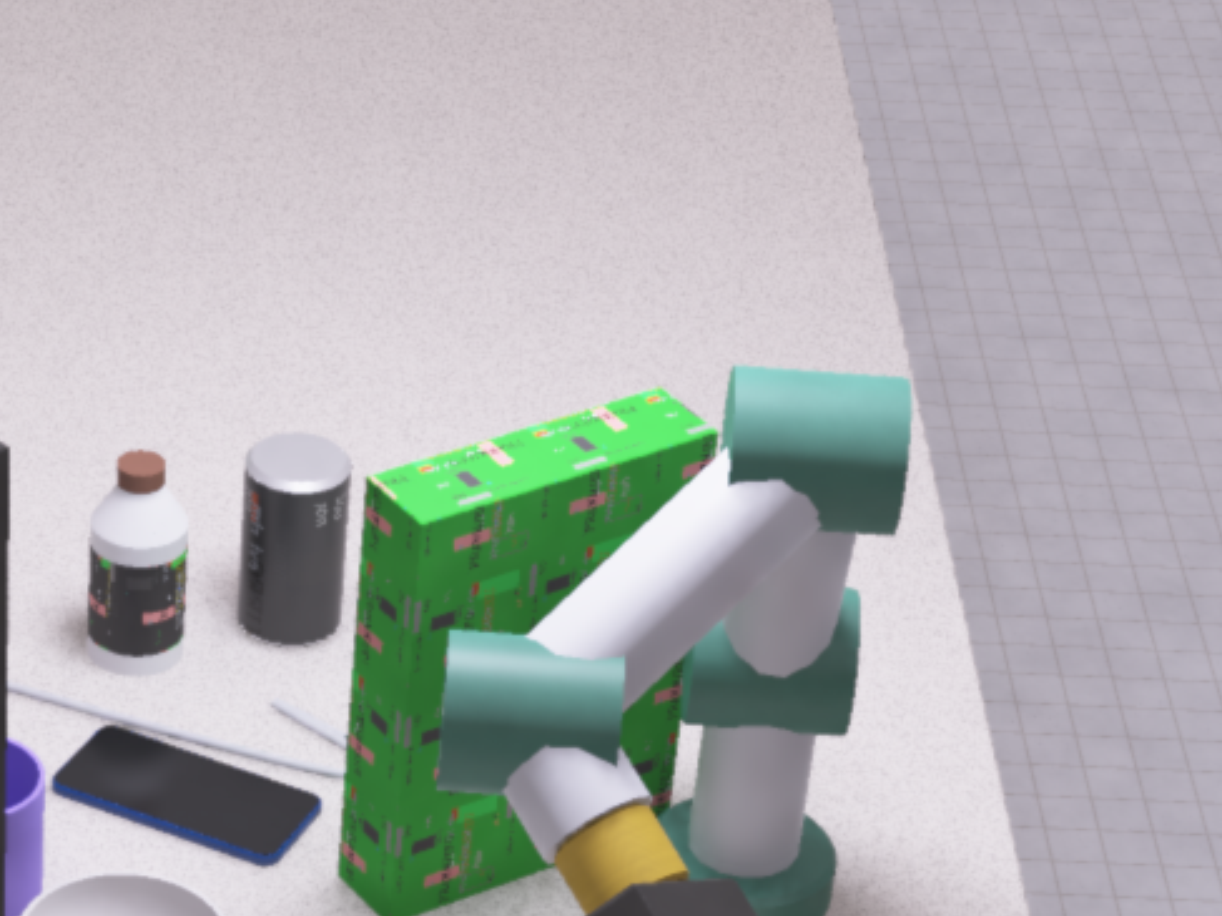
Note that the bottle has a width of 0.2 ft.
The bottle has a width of 0.2 ft.
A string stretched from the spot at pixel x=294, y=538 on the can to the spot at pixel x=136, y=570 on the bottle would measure 0.3 ft.
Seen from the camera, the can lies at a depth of 8.6 ft.
